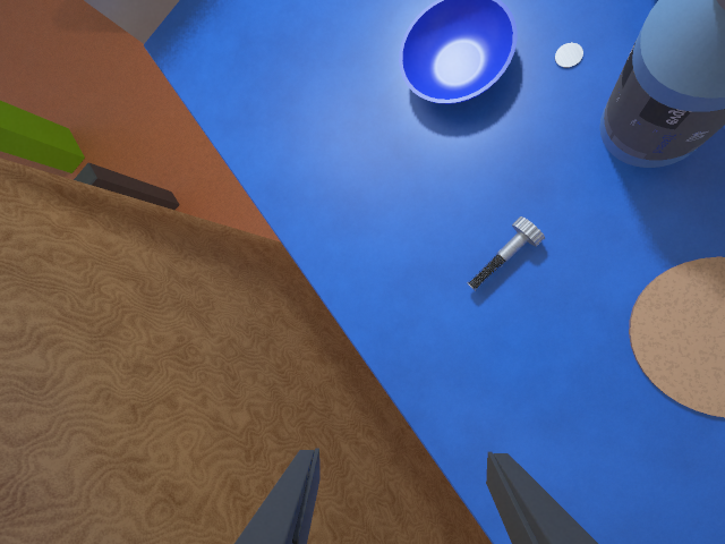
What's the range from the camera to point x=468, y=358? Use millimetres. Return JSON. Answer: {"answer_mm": 315}
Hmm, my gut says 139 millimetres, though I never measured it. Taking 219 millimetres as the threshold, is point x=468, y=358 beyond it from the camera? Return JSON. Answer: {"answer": true}
